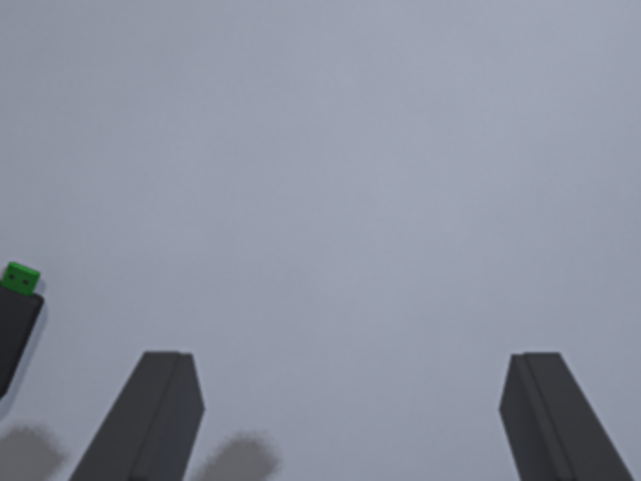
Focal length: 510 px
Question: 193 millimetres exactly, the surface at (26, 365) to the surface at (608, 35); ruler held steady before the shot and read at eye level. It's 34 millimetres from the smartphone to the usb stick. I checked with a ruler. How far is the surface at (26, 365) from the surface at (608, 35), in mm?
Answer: 193

